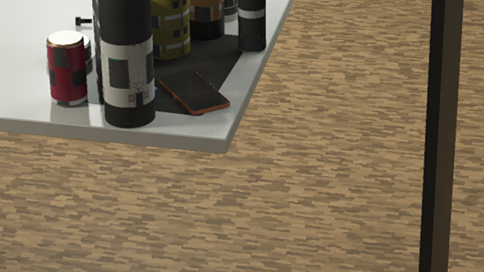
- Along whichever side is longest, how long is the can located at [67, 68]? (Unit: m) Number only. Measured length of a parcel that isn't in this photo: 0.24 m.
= 0.13
